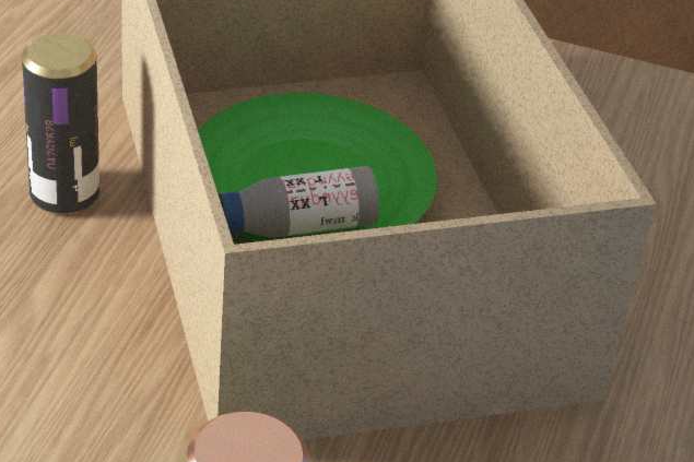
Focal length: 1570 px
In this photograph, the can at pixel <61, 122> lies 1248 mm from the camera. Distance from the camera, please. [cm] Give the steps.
Distance ≈ 124.8 cm, as given
There's nothing to calculate: the depth is 124.8 cm.
